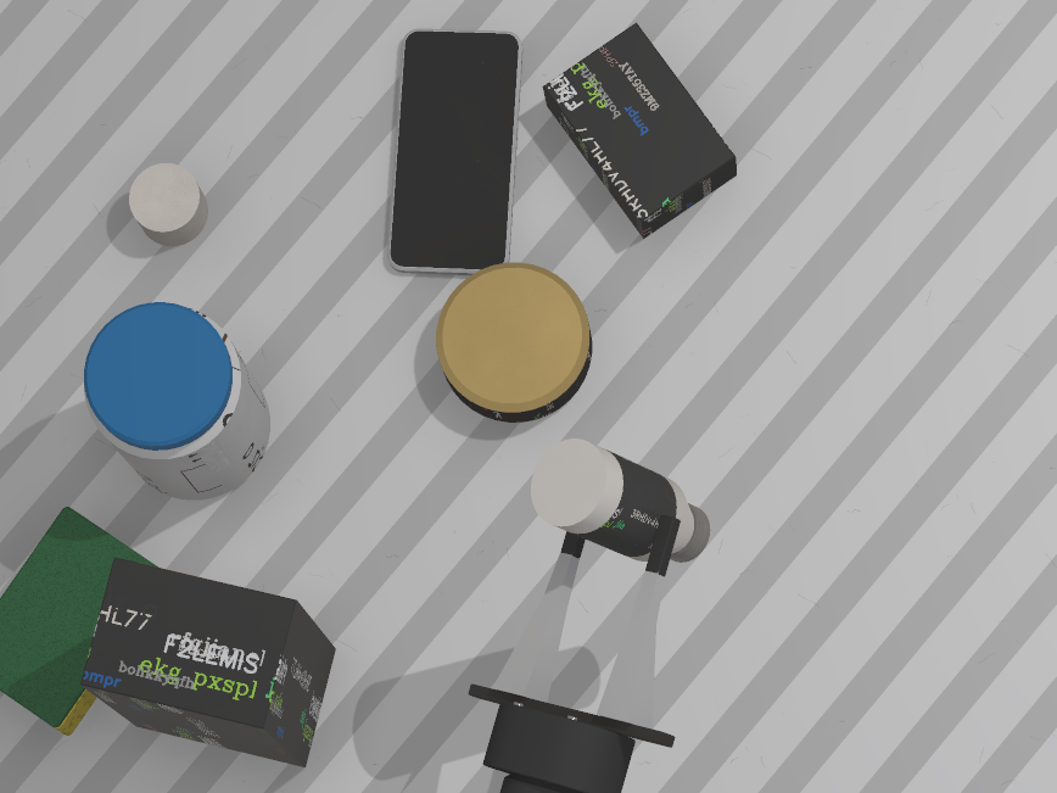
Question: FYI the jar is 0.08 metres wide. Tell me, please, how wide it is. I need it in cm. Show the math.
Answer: True size ≈ 8.0 cm (from the question)
No estimate is needed, so the answer is 8.0 cm.
